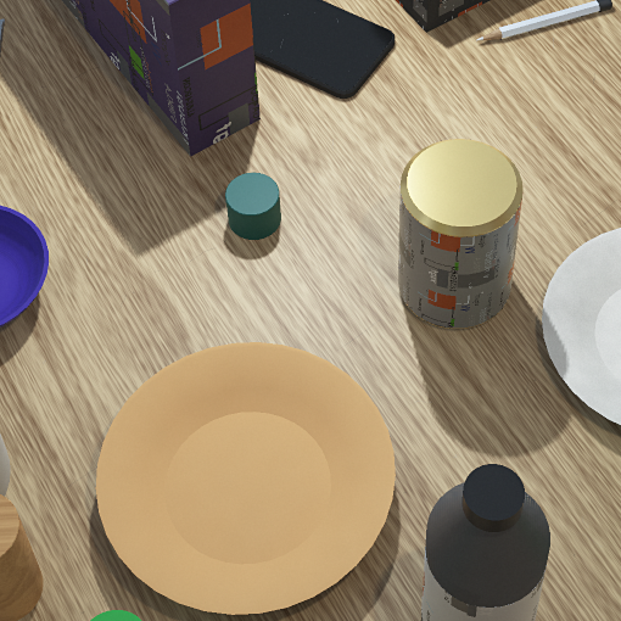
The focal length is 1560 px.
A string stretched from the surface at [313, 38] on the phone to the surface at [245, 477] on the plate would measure 35.6 cm.
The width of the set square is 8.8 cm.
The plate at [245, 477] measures 17.5 cm across.
